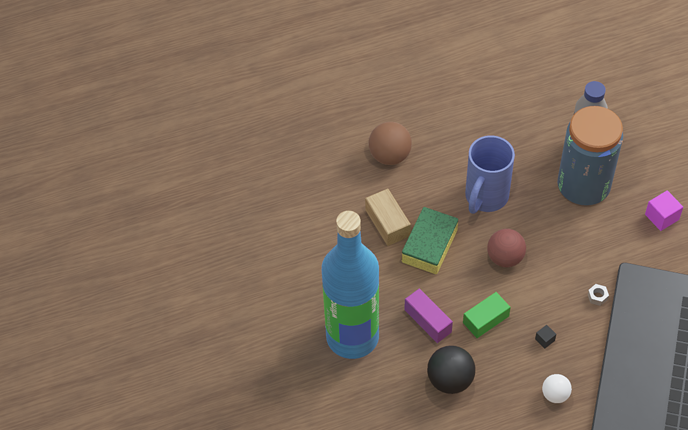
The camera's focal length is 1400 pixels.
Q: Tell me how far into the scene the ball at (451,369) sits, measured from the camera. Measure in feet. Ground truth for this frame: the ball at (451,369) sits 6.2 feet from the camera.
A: 6.2 feet
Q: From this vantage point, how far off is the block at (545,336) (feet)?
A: 6.4 feet
